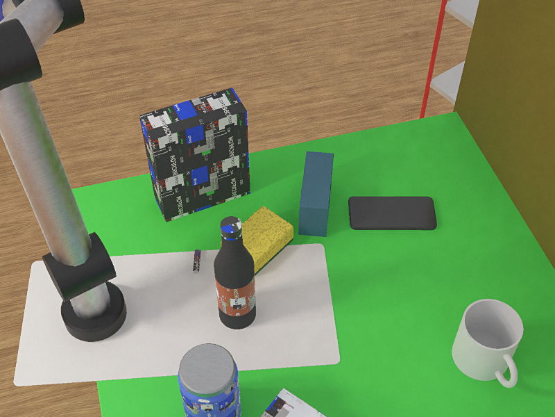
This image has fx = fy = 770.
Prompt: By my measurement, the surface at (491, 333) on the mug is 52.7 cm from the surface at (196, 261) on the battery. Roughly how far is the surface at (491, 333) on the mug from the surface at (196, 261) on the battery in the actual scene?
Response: 52.7 cm.

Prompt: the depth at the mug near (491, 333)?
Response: 130.4 cm.

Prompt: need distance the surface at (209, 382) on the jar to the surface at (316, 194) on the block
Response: 44.5 cm.

